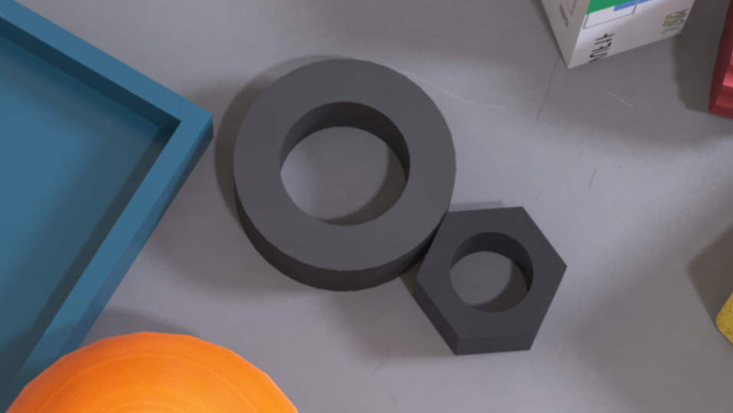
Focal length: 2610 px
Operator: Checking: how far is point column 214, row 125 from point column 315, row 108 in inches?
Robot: 1.2
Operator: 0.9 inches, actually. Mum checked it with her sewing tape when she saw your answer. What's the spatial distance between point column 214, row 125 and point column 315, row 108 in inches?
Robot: 0.9
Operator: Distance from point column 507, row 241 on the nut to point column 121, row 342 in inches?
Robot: 3.1
